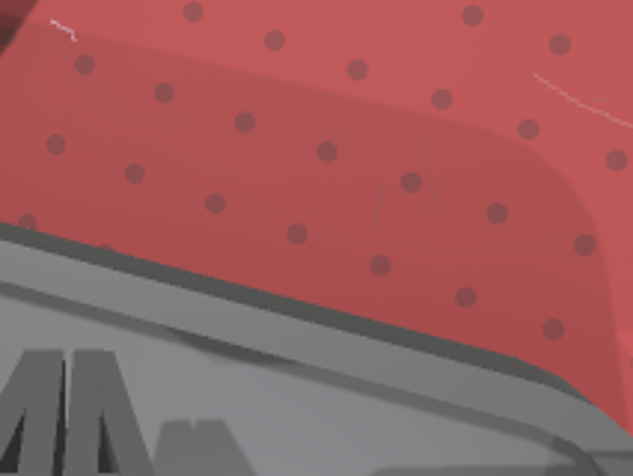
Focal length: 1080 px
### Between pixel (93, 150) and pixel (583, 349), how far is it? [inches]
3 inches

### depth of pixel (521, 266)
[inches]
6.4 inches

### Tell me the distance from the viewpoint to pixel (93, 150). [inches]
6.3 inches

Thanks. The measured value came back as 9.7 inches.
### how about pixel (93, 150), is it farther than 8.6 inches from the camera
yes

